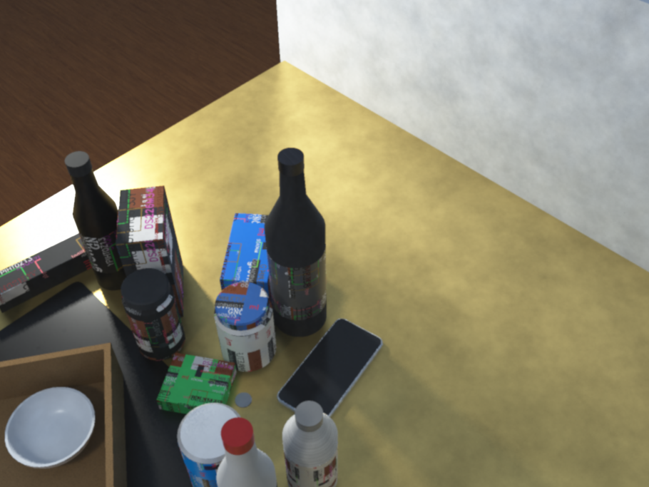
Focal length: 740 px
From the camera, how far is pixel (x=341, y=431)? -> About 93.8 centimetres.
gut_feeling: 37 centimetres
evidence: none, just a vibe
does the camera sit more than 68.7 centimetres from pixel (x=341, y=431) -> Yes
